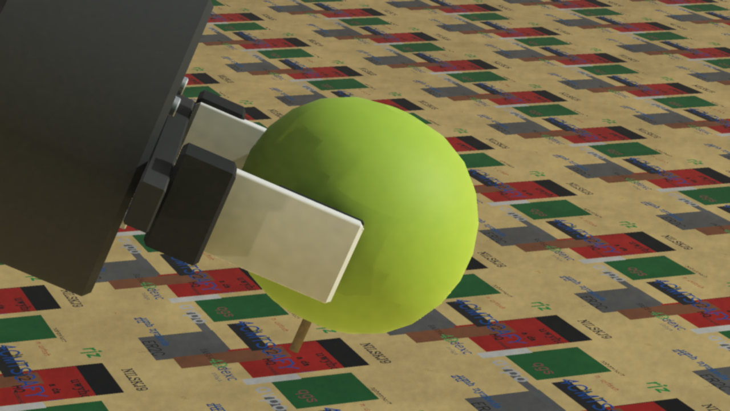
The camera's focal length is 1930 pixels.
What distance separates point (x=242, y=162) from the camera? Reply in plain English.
I'd say 52 cm.
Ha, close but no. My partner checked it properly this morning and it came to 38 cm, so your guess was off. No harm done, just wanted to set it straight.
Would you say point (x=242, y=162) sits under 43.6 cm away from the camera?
yep
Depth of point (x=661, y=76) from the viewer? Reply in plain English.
159 cm.
